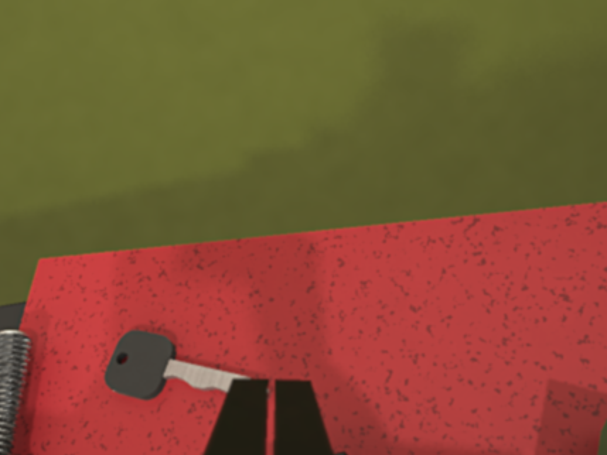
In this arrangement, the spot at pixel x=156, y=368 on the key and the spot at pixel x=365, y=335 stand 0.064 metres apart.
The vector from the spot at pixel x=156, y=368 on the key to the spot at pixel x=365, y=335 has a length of 0.064 metres.
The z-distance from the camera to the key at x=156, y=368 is 0.193 metres.
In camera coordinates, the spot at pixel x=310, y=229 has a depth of 0.728 metres.
